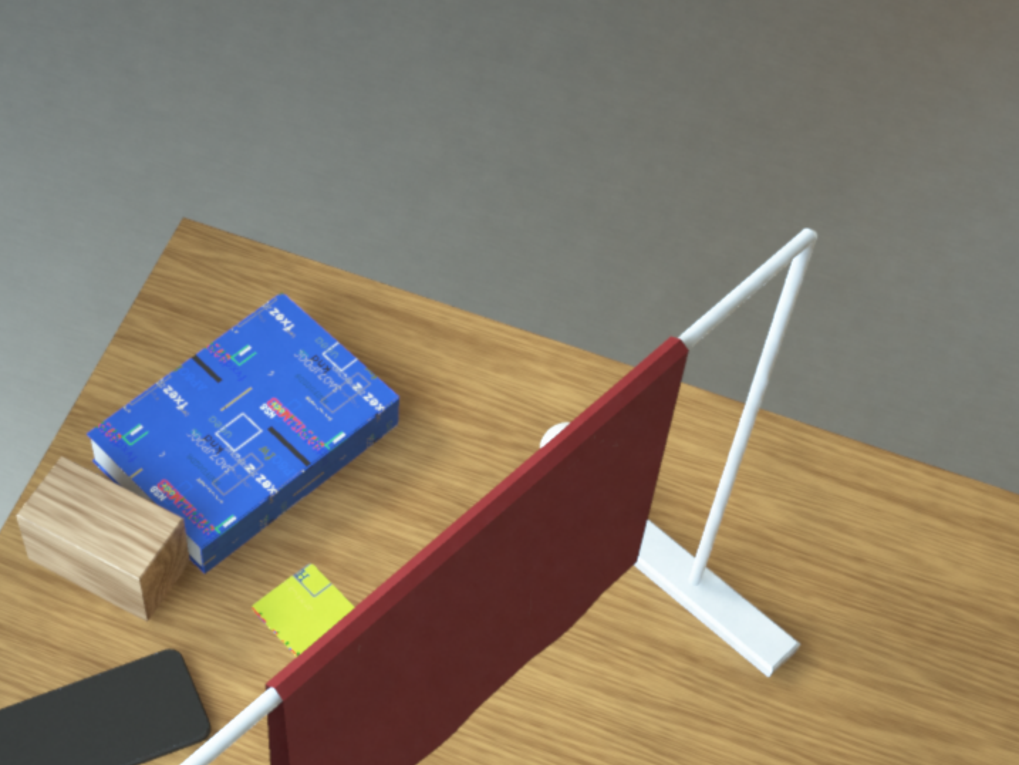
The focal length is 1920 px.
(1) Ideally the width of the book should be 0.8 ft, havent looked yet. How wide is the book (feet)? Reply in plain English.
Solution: The span of the book from edge to edge is 0.6 ft.
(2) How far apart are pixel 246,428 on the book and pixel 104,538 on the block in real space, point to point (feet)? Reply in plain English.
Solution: Taking depth into account, pixel 246,428 on the book and pixel 104,538 on the block are 0.5 ft apart.
